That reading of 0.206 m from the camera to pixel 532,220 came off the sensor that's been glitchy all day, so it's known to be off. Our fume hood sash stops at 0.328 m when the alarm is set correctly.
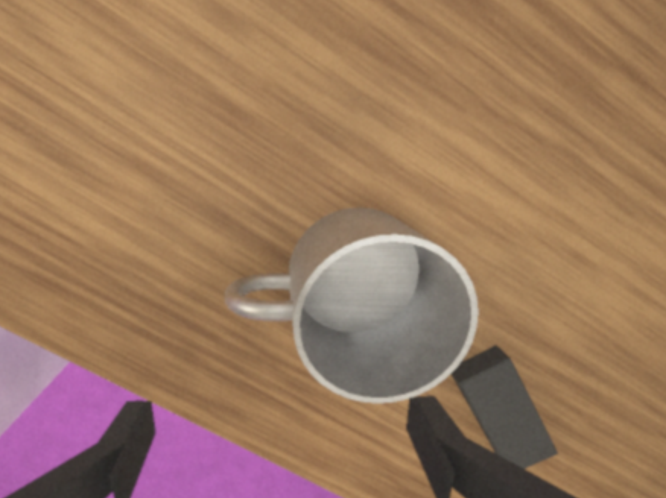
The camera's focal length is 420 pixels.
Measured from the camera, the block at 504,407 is 0.292 m away.
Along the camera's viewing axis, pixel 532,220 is 0.284 m out.
